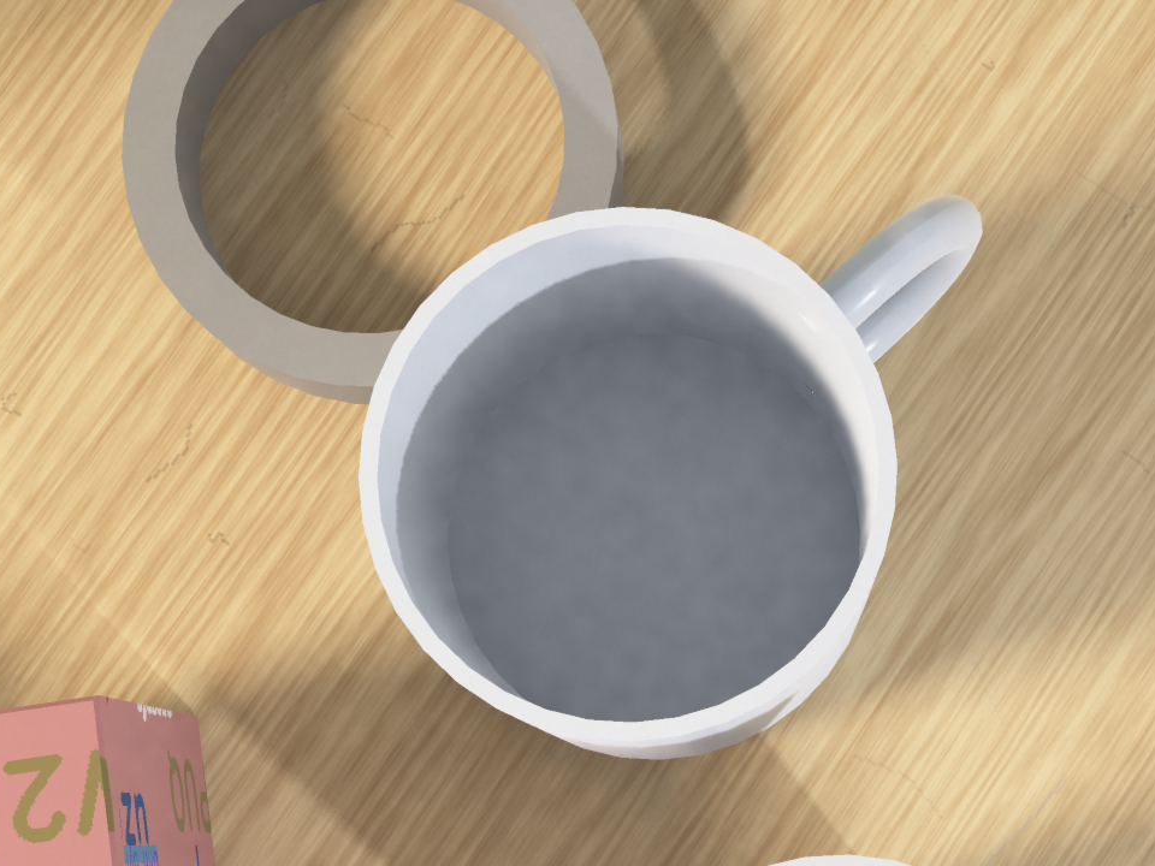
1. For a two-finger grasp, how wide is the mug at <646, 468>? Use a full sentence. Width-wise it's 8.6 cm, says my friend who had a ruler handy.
The physical width of the mug at <646, 468> comes out to 8.6 cm.
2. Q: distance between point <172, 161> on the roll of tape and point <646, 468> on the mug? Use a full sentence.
A string stretched from point <172, 161> on the roll of tape to point <646, 468> on the mug would measure 11 cm.
